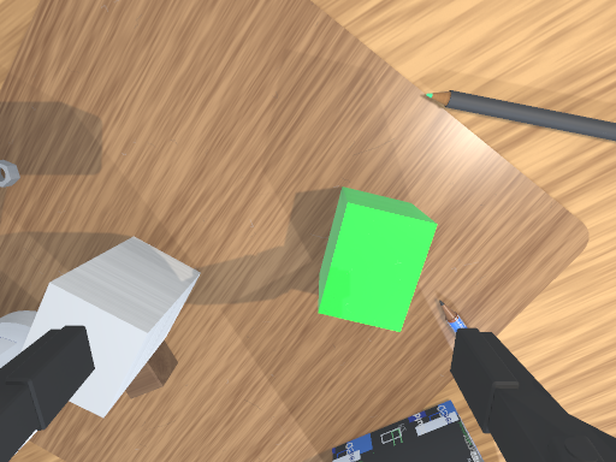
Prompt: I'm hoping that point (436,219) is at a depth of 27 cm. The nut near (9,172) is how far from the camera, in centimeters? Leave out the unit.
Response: 19.8

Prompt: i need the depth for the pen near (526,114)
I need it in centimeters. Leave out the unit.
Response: 17.7

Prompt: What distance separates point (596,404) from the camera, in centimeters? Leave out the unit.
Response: 23

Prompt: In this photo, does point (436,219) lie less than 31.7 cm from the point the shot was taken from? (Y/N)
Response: Y

